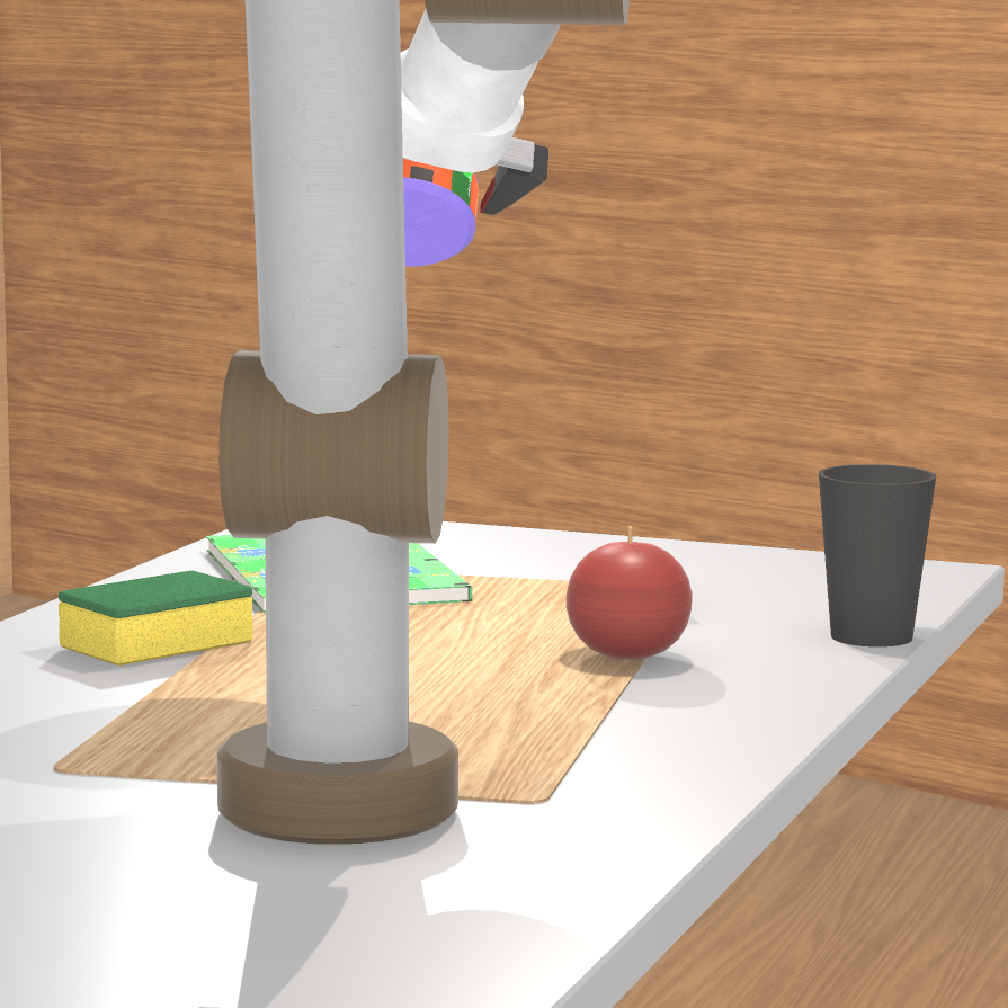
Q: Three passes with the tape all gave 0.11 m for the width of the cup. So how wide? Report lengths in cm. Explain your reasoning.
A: Actual span = 11.0 cm (given)
No estimate is needed, so the answer is 11.0 cm.
